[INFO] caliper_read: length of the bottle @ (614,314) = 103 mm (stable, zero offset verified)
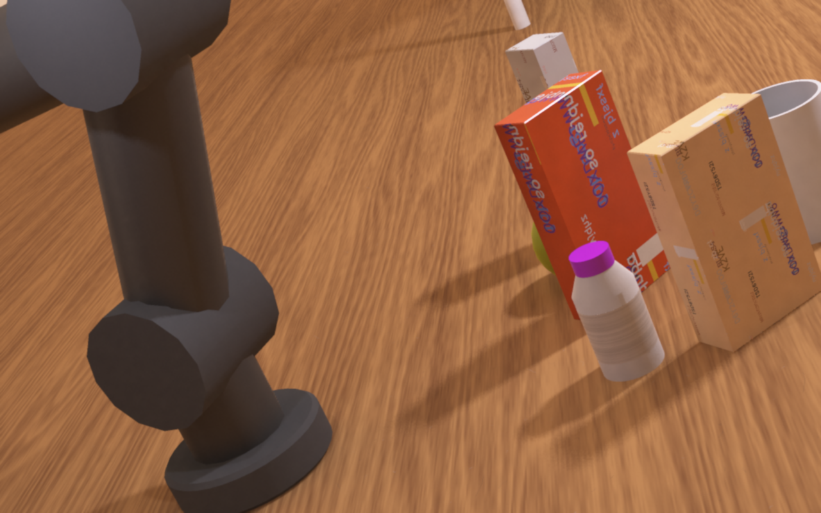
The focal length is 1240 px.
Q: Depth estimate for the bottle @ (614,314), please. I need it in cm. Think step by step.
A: Actual span = 10.3 cm (your figure)
Opposite edges: (585, 245), (639, 376)
Span in pixels = √((639 − 585)² + (376 − 245)²) = 142 px
Distance from the camera = focal length × actual span ÷ span in pixels = 1240 × 10.3 ÷ 142 = 89.9 cm
